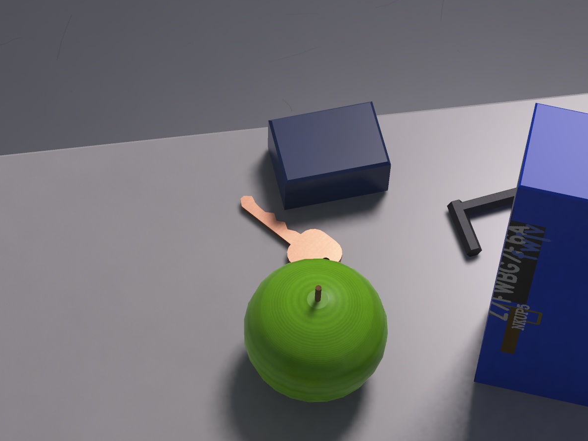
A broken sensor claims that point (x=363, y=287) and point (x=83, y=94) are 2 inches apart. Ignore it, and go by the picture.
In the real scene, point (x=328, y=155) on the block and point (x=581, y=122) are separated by 7 inches, point to point.
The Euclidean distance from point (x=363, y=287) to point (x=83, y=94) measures 37 inches.
